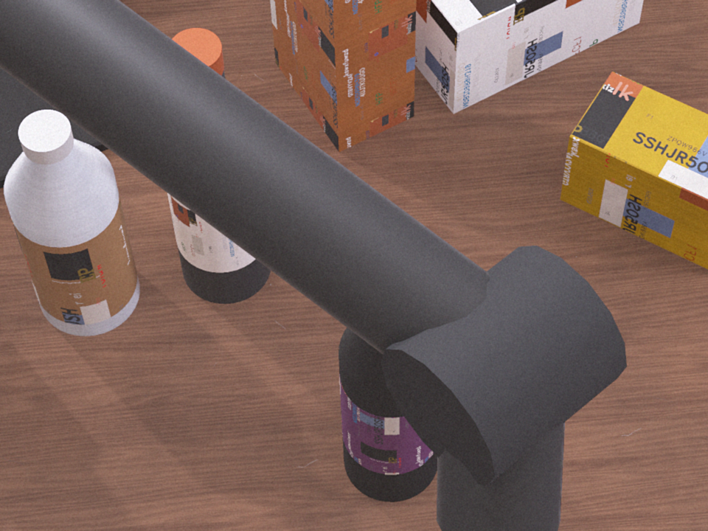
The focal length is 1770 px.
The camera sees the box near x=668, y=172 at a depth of 113.8 centimetres.
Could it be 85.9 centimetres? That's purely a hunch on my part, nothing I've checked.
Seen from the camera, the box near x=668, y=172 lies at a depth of 113.8 centimetres.
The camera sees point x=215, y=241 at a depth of 111.4 centimetres.
